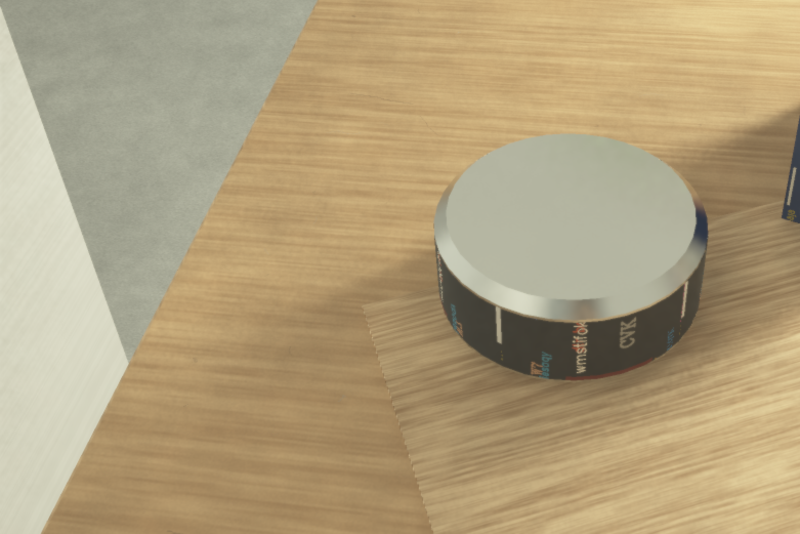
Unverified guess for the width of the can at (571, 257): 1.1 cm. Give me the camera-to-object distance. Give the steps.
Real span ≈ 8.0 cm
Edge pixels: (436, 257), (705, 257)
Apparent span = 705 - 436 = 269 px
Focal length ≈ 1110 px
Depth = focal length × real span / apparent span = 1110 × 8.0 / 269 = 33.0 cm
